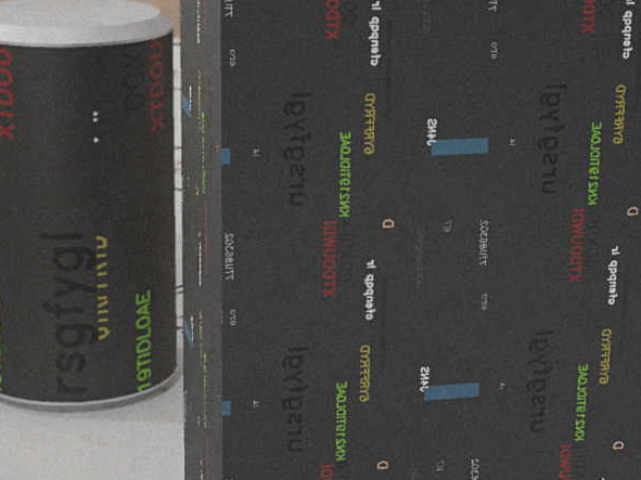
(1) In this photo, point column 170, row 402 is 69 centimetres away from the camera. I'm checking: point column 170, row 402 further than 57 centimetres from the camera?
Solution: yes
